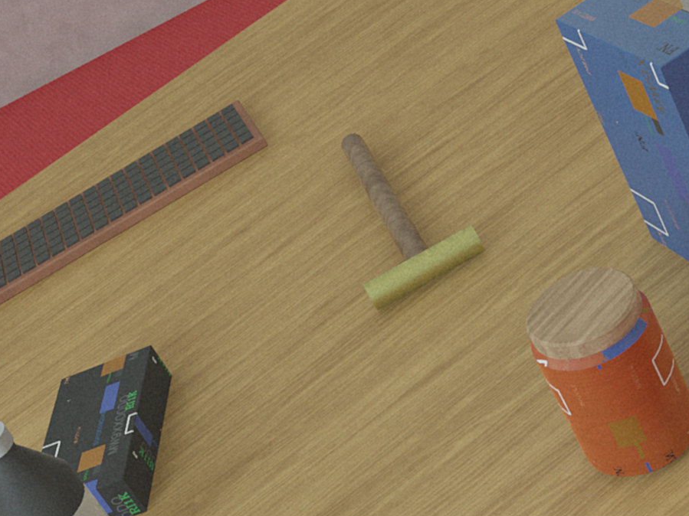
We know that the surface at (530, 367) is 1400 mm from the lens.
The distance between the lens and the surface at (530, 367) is 1400 mm.
